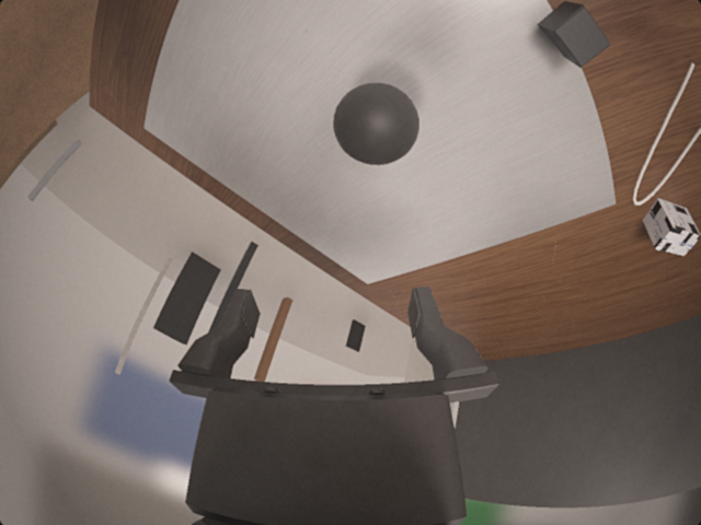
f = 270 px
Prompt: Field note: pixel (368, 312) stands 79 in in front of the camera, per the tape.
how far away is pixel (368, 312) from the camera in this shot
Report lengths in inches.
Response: 79 in

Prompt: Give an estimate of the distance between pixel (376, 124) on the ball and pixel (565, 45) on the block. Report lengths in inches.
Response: about 4 in

